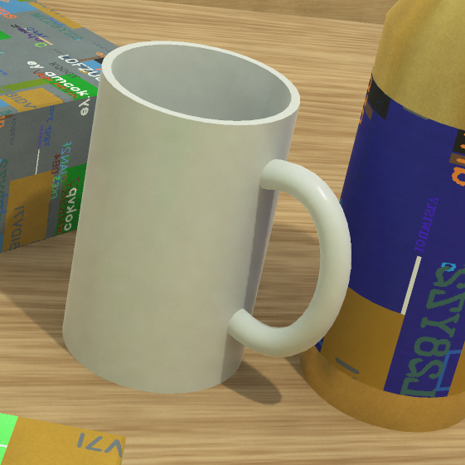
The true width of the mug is 92mm.
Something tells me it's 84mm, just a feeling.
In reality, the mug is 92mm wide.
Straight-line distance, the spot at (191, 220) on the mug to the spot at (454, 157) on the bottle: 85mm.
